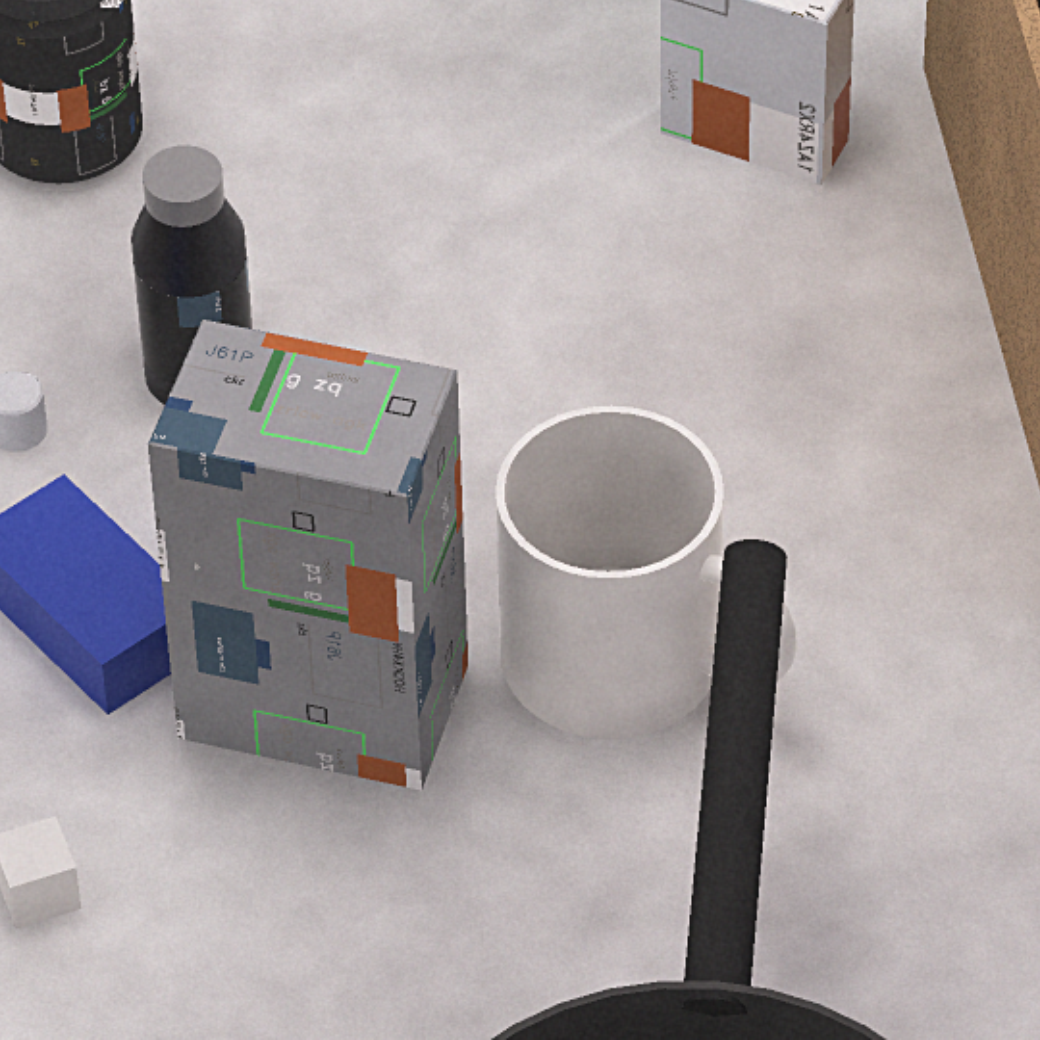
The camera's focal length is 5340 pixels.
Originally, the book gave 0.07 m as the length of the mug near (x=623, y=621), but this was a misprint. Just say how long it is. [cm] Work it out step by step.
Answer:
Distance: about 194.4 cm
Edges: (609, 407), (609, 738)
Size in the image = 738 - 407 = 331 px
True size = distance * size in the image / focal length = 194.4 * 331 / 5340 = 12.0 cm
